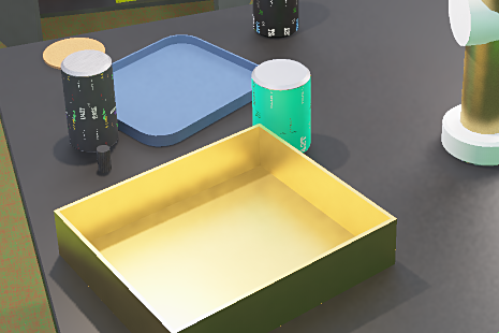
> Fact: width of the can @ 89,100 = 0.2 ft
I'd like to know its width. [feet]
0.2 ft
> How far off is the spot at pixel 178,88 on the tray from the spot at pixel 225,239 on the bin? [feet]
1.1 ft
